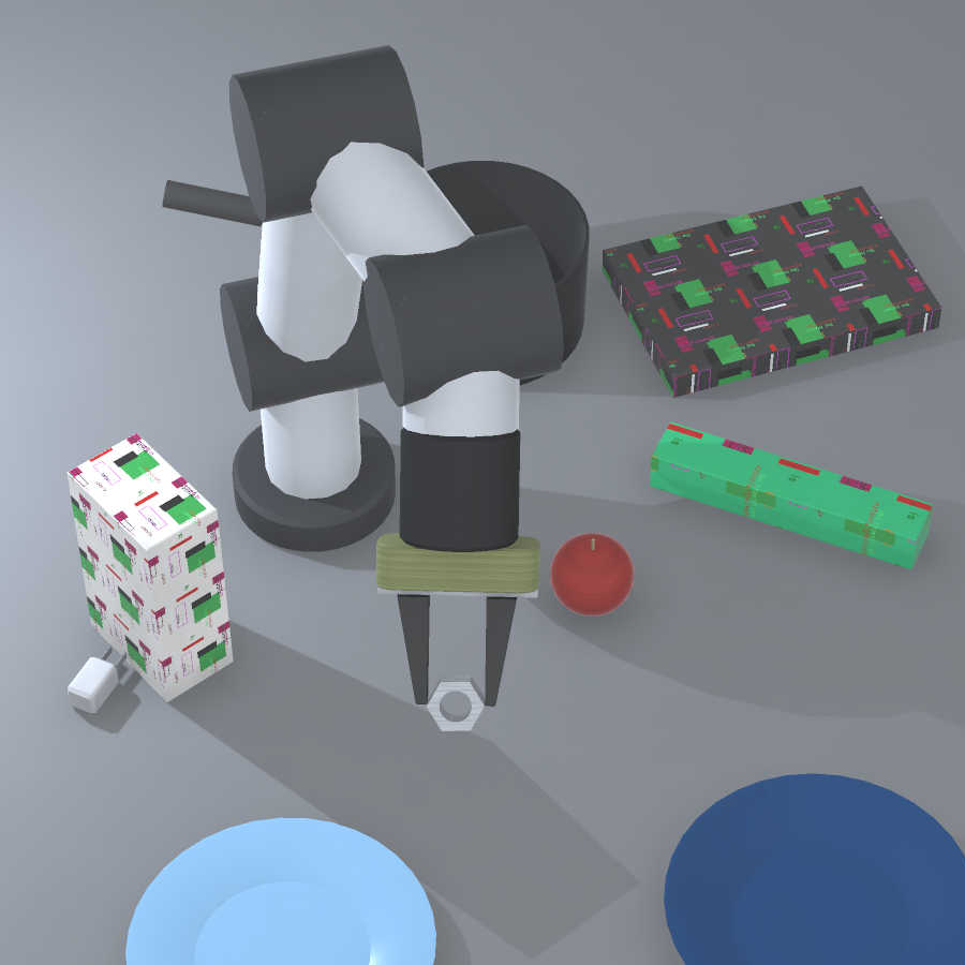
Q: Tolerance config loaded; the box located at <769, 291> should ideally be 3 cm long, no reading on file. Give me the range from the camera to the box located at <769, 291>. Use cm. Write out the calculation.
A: Physical size: about 23.9 cm
Edge pixels: (632, 325), (905, 253)
Size in pixels = sqrt((905 - 632)^2 + (325 - 253)^2) = 282 px
Focal length: about 3000 px
Depth = focal length * physical size / size in pixels = 3000 * 23.9 / 282 = 254.3 cm
